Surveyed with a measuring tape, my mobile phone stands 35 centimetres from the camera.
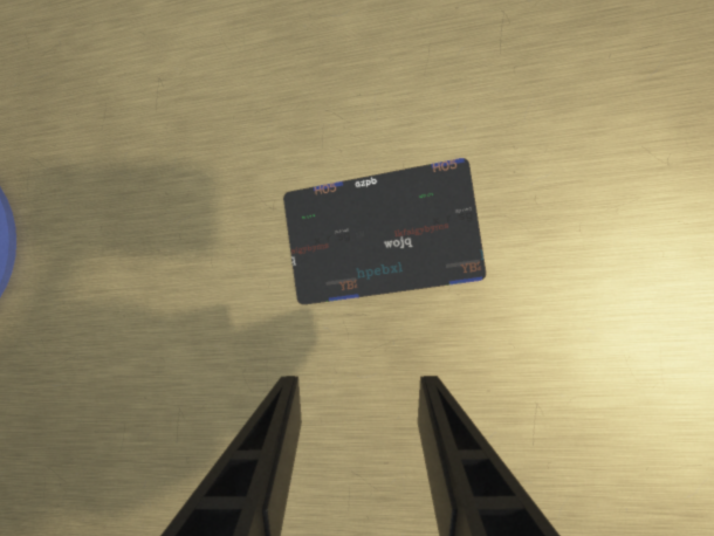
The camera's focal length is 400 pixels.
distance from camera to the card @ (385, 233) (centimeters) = 18
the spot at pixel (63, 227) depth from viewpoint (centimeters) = 21
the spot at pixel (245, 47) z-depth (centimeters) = 19
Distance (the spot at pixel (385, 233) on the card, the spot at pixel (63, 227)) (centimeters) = 17
